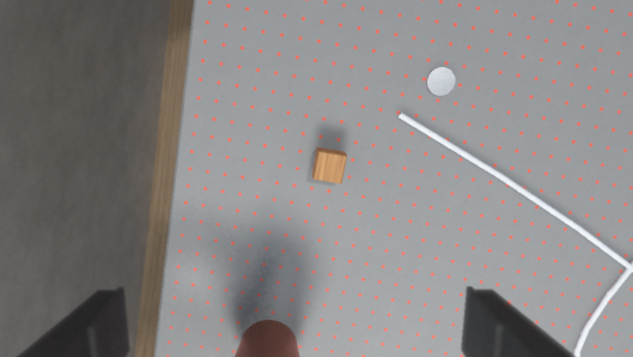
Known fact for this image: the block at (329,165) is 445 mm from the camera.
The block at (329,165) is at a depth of 445 mm.
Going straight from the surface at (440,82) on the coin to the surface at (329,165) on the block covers 137 mm.
